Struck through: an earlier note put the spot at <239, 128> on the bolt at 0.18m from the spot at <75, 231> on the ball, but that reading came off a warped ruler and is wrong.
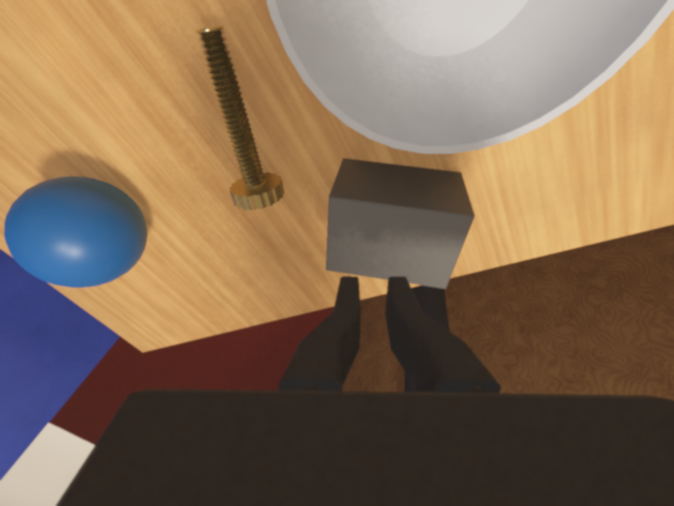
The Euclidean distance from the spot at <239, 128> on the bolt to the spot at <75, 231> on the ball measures 0.1m.
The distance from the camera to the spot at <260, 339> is 1.64m.
